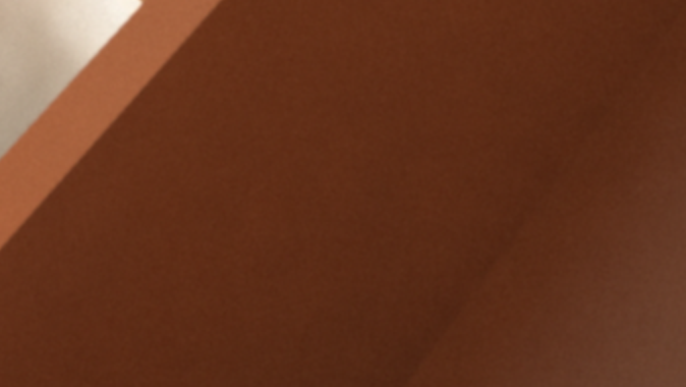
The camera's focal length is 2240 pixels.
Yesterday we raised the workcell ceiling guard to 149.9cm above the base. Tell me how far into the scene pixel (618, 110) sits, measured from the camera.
Roughly 45.2cm.
